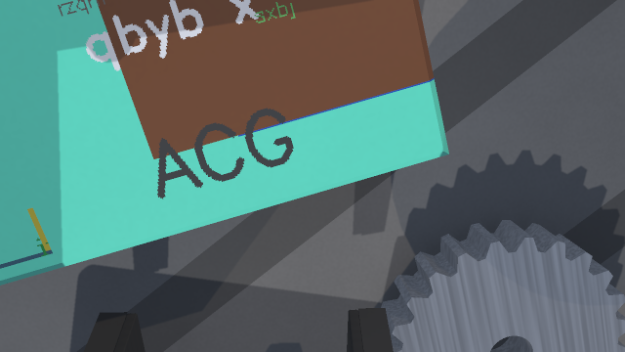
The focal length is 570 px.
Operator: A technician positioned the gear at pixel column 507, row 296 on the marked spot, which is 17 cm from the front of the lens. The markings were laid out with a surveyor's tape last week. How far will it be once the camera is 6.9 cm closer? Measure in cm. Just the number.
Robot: 10.1
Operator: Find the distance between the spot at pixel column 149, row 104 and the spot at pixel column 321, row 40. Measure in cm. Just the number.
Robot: 2.7
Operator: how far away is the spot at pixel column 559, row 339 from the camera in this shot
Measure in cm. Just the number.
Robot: 17.6
